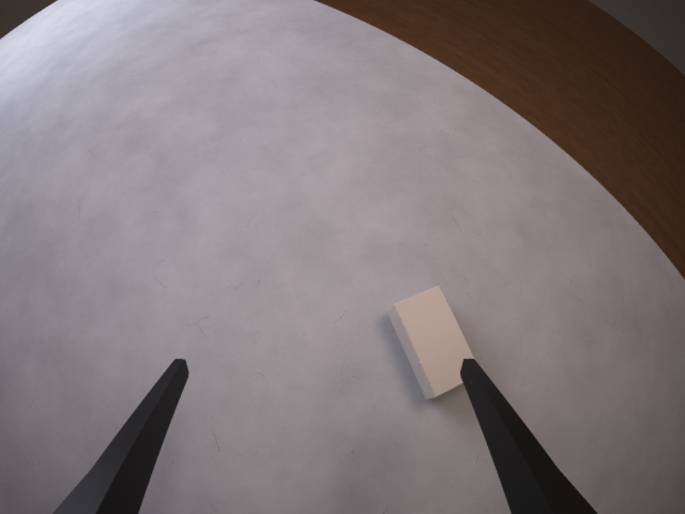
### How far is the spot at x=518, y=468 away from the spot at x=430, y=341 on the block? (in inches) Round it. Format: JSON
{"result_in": 4}

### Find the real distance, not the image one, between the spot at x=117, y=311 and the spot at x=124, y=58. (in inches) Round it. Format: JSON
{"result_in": 12}

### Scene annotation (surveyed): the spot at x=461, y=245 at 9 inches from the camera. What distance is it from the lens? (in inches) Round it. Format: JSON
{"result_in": 9}

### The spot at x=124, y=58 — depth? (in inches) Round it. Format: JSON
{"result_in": 13}

